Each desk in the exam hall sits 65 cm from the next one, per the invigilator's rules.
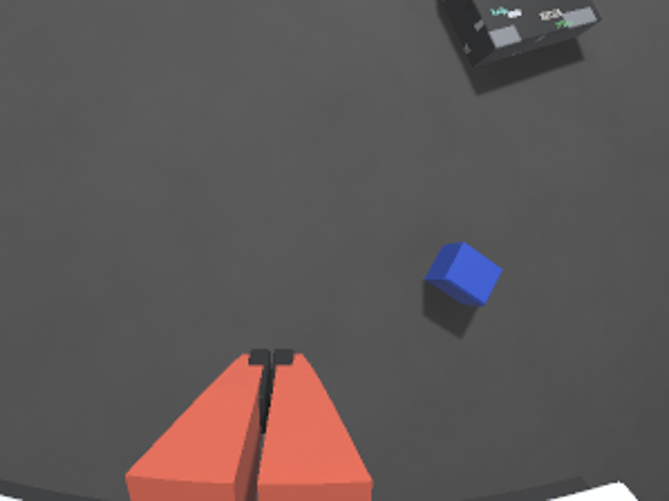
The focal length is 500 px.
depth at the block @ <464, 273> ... 29 cm
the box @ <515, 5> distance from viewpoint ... 30.7 cm
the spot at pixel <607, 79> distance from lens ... 37 cm
